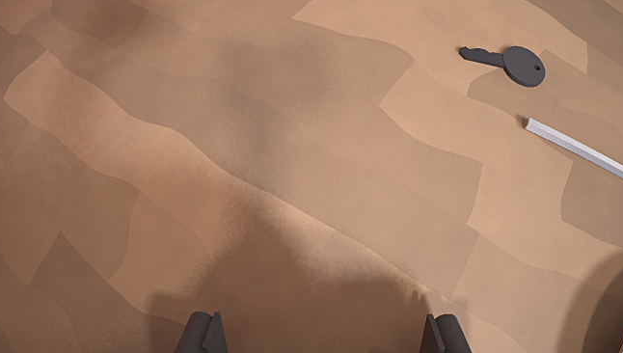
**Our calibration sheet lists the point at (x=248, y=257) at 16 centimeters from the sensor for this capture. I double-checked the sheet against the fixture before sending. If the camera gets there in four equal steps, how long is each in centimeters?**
That would be 4 centimeters.

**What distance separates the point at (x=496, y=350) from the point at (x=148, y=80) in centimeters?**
I get 22.9 centimeters.

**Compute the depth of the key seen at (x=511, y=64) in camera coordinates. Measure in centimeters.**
19.2 centimeters.

